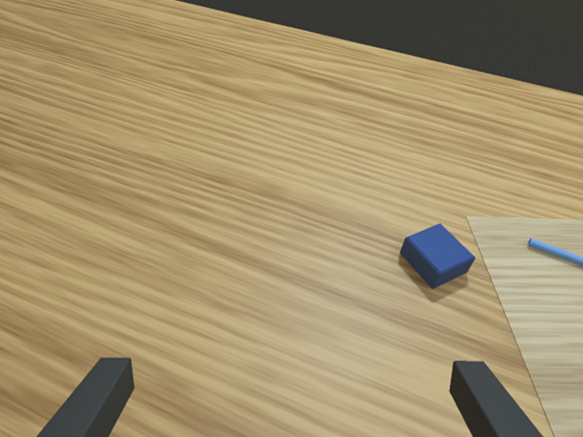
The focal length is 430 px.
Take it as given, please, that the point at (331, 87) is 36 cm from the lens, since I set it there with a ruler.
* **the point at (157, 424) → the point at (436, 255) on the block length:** 15 cm
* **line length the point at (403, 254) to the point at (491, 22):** 190 cm
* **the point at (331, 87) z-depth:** 36 cm
